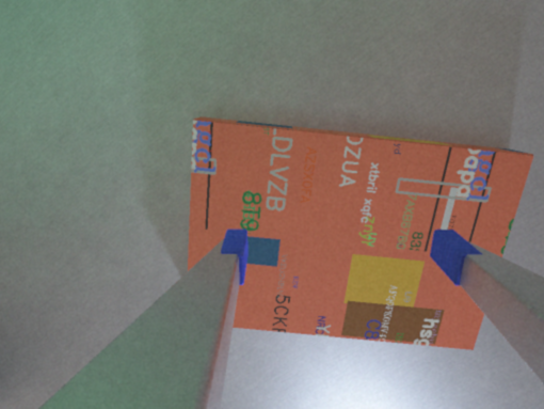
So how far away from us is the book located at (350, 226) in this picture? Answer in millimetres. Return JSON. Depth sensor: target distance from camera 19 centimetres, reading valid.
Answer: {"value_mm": 190}
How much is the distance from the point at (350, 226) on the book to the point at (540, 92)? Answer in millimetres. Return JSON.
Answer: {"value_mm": 124}
